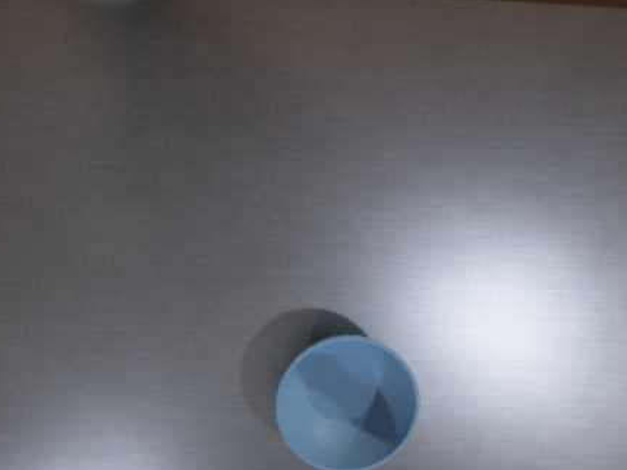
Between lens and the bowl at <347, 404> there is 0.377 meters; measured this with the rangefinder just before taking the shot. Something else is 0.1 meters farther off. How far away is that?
0.477 meters.

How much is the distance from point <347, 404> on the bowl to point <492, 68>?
~0.283 meters.

